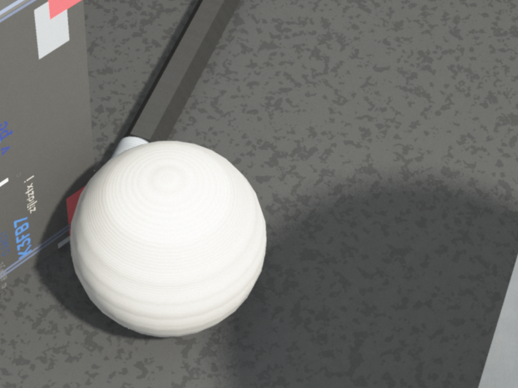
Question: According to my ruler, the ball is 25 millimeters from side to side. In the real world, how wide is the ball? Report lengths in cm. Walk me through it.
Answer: Actual span ~ 2.5 cm (given)
So the width is 2.5 cm.
